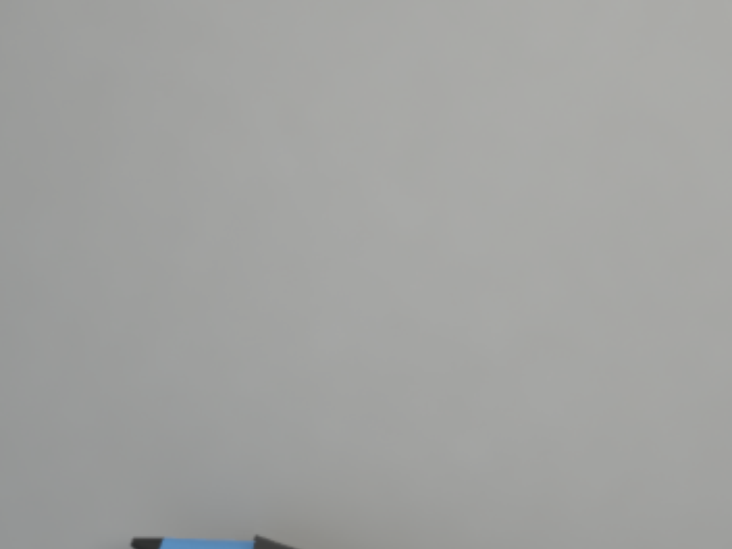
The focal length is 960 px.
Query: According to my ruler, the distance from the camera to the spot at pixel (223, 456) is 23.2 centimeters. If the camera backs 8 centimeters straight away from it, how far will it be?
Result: 31.2 centimeters.
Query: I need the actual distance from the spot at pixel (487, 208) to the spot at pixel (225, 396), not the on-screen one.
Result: 7.6 centimeters.
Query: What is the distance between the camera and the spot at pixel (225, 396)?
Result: 22.8 centimeters.
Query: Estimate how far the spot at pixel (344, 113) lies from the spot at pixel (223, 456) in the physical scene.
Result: 8.7 centimeters.
